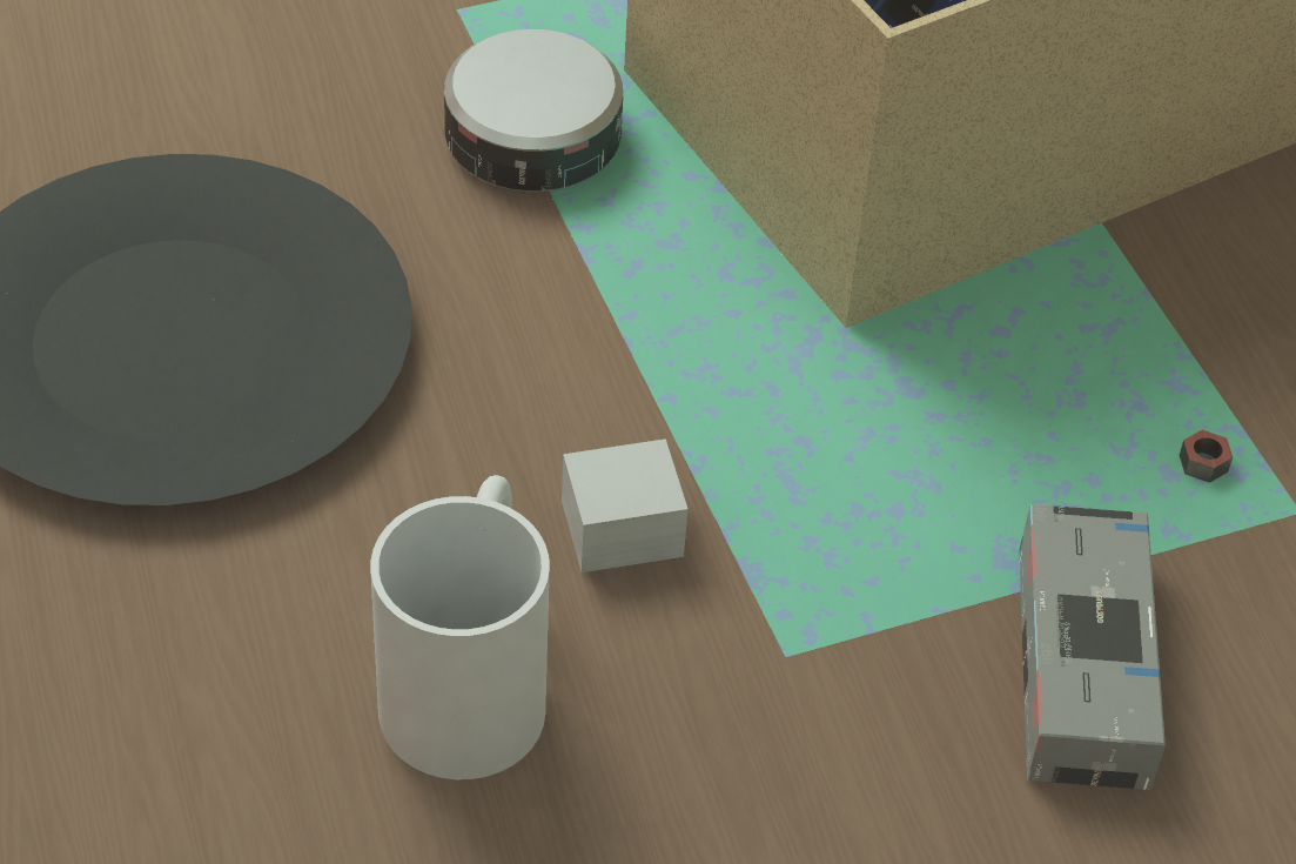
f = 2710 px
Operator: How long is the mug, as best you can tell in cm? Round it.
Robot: 11cm.
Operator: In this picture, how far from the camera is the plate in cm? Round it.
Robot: 122cm.
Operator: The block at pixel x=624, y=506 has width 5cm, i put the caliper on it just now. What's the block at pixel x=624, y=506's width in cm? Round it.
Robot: 5cm.
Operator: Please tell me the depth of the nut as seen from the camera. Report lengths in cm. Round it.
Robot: 119cm.
